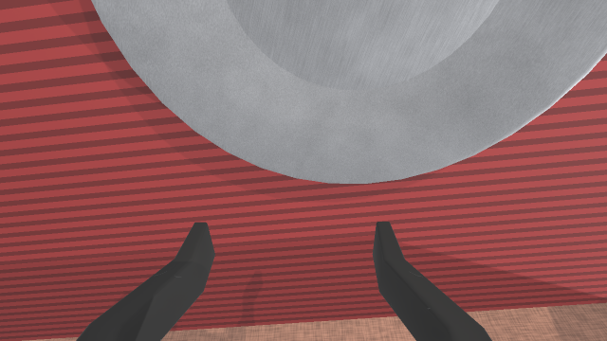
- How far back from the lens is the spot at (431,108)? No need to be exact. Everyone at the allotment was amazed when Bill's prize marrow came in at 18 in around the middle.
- 8 in
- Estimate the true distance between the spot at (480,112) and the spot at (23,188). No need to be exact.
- 12 in
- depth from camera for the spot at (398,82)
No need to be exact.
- 8 in
